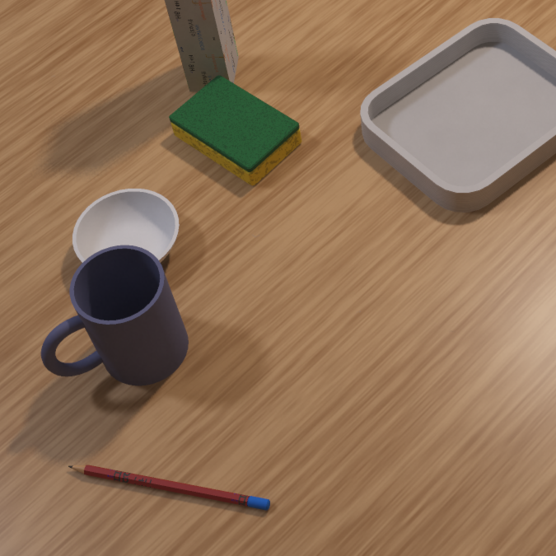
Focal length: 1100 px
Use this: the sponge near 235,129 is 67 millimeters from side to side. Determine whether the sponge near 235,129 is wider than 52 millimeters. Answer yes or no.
yes

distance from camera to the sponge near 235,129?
921 millimeters

